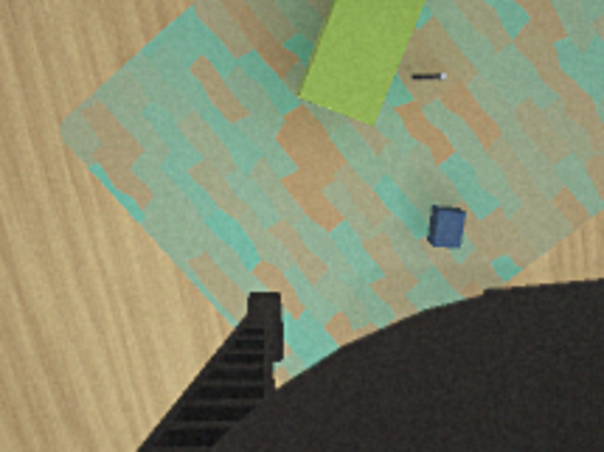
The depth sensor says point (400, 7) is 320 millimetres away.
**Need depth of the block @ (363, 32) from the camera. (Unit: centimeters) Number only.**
32.2

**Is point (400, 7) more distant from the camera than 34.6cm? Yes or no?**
No

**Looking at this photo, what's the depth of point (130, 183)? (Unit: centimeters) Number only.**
38.2

